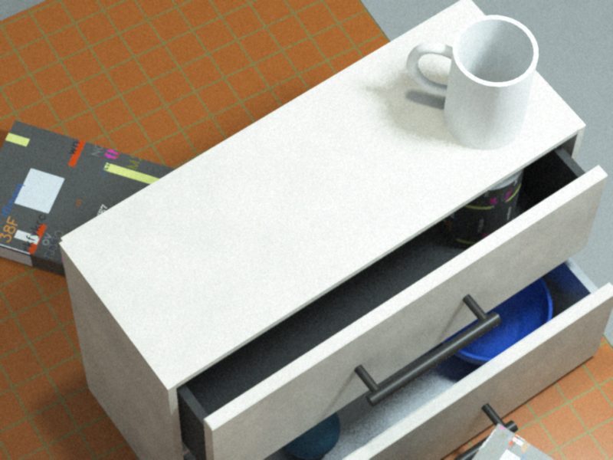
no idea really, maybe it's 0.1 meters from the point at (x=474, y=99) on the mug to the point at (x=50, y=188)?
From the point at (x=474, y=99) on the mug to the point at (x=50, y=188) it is 0.52 meters.
